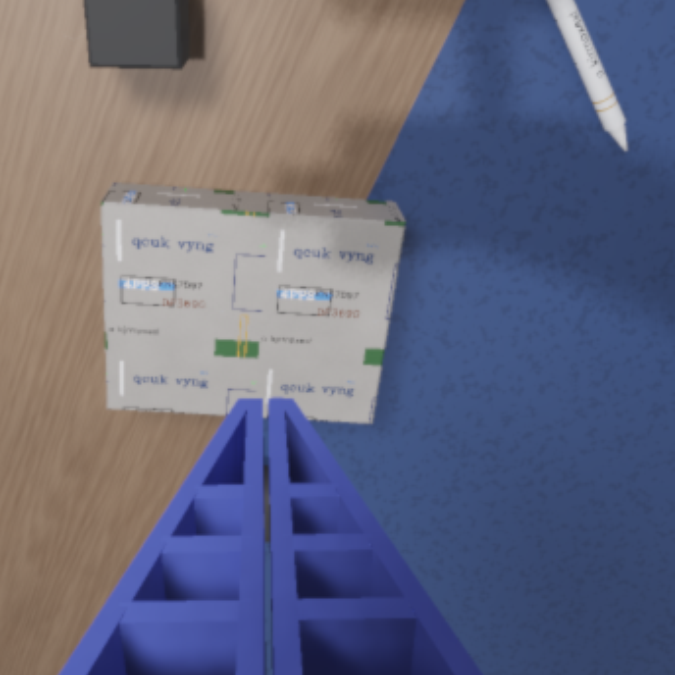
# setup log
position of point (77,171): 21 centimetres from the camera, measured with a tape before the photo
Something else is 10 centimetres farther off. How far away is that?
31 centimetres
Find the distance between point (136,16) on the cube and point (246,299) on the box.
Around 8.6 centimetres
